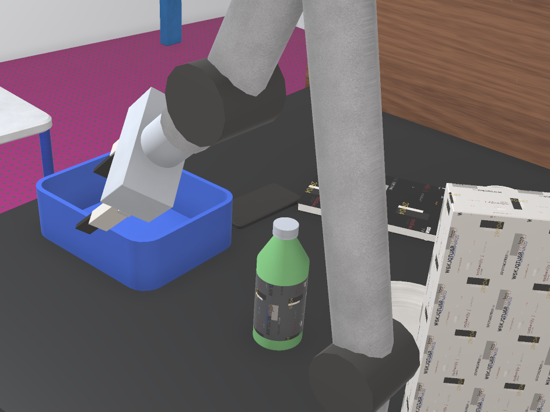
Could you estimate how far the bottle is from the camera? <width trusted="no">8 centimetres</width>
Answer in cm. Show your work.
True size: about 6.2 cm
Edge pixels: (255, 282), (307, 285)
Size in the image = sqrt((307 - 255)^2 + (285 - 282)^2) = 52 px
Focal length: about 760 px
Distance from the camera = focal length * true size / size in the image = 760 * 6.2 / 52 = 90.6 cm
